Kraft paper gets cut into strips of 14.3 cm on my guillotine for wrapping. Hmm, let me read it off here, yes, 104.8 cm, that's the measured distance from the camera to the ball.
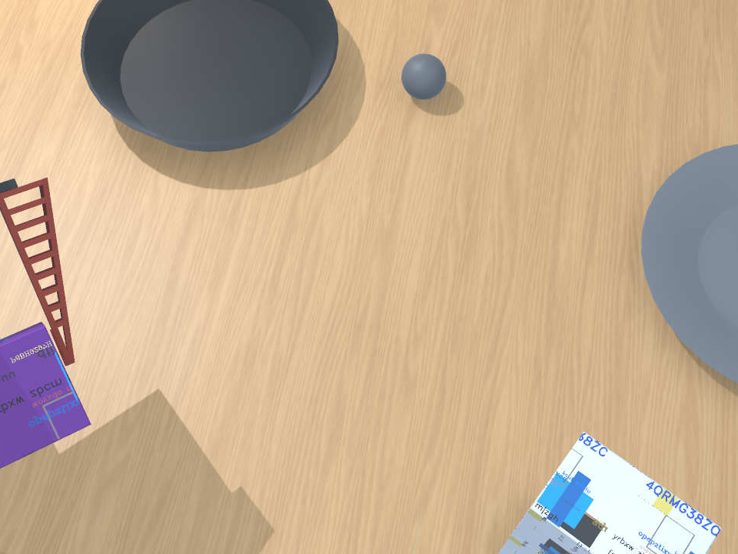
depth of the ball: 104.8 cm.
